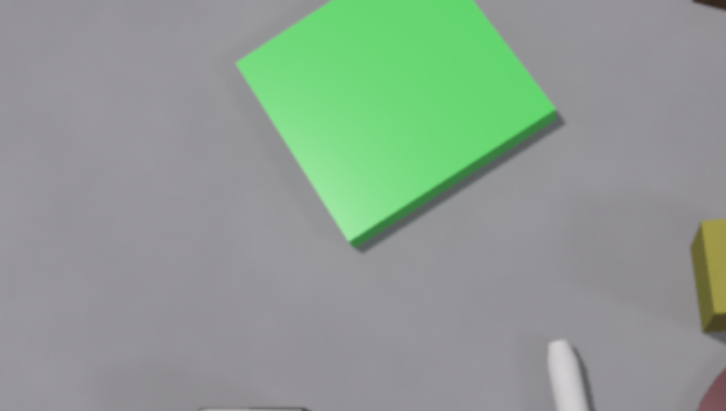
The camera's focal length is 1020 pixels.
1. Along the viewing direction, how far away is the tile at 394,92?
15 in.
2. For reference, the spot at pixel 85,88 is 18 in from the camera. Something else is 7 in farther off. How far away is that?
25 in.
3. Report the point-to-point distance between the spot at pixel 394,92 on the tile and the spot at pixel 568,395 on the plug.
5.5 in.
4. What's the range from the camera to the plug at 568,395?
14.3 in.
